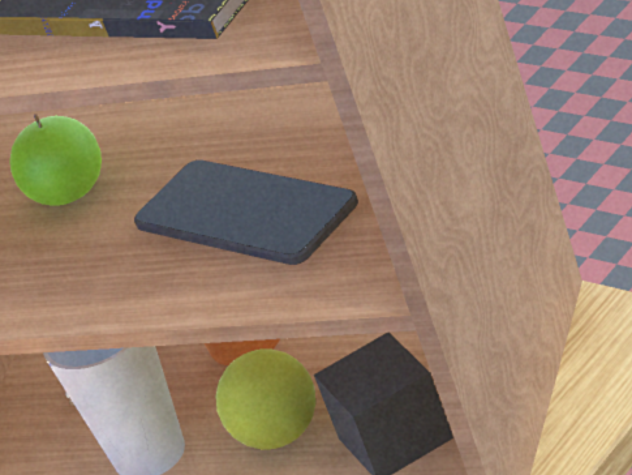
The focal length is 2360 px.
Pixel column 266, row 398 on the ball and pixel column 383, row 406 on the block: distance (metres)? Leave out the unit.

0.09

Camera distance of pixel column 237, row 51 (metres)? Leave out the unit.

1.3

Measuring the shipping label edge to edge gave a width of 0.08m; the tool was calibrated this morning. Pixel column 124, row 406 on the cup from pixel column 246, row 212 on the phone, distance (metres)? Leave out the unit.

0.17

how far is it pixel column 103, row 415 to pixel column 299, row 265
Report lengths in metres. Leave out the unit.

0.21

